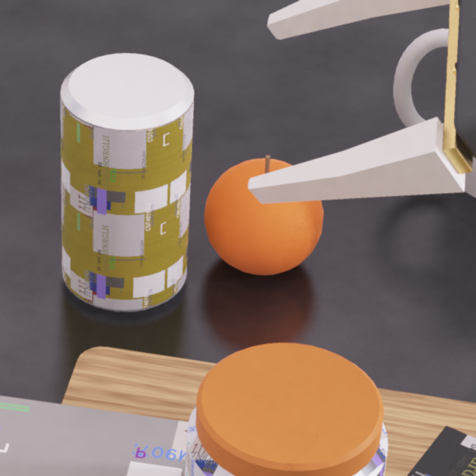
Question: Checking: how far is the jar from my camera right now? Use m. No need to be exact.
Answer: 0.8

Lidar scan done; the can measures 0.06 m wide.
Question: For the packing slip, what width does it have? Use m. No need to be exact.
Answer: 0.06

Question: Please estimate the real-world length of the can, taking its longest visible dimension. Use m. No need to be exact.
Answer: 0.12

